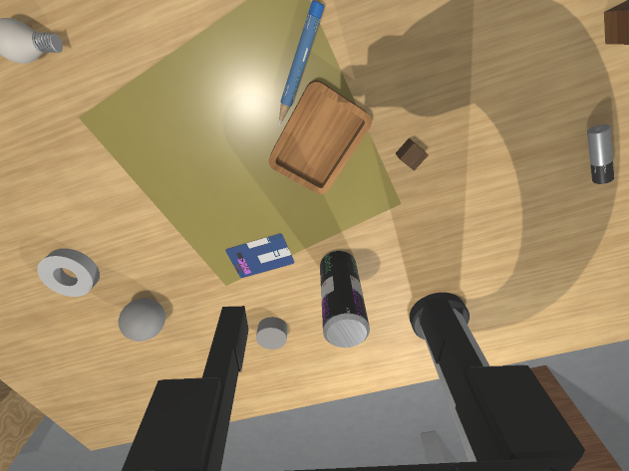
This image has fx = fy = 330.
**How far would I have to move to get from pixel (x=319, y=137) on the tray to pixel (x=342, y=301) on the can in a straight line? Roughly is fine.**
Around 0.19 m.

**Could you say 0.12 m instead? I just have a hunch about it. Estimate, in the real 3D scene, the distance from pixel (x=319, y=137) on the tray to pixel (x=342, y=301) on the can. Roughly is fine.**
Around 0.19 m.

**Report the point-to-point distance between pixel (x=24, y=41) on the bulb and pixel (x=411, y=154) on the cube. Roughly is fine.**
Around 0.4 m.

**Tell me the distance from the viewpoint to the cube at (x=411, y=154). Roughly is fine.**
Around 0.38 m.

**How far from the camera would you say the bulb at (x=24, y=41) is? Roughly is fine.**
Around 0.31 m.

